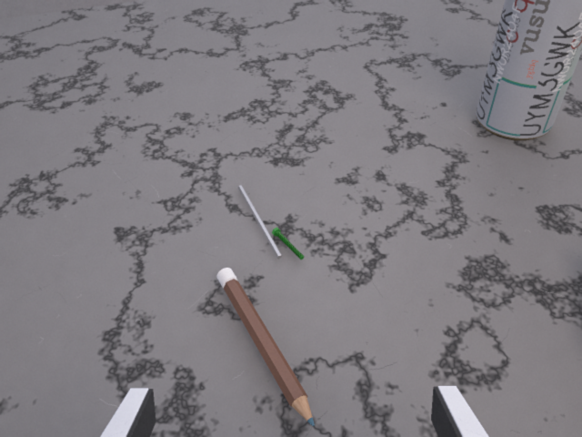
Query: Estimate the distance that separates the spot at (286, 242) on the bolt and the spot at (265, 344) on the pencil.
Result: 0.07 metres
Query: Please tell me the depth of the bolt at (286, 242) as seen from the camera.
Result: 0.286 metres
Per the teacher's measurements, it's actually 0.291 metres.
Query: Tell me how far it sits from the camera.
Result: 0.291 metres
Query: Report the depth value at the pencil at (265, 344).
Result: 0.238 metres
